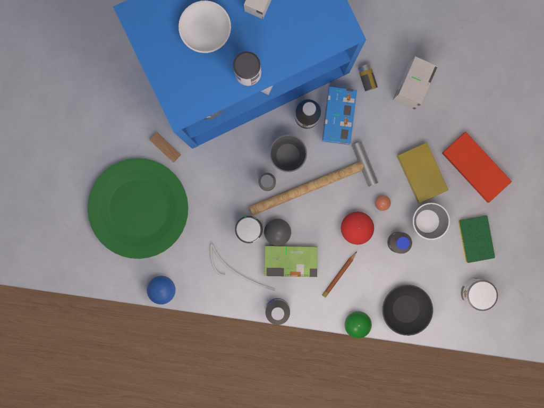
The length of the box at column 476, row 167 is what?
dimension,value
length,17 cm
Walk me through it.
Actual span ≈ 17.0 cm (your figure)
So the length is 17.0 cm.
